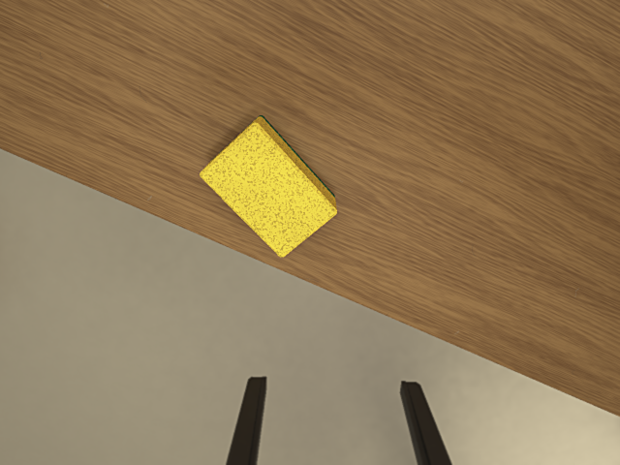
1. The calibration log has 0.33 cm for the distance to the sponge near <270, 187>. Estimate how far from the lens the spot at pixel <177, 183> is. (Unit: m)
Around 0.374m
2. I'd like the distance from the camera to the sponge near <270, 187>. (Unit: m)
That 0.33 cm doesn't fit this picture. I'd estimate 0.334m.
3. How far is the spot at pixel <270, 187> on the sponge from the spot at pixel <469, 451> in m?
Around 1.587m
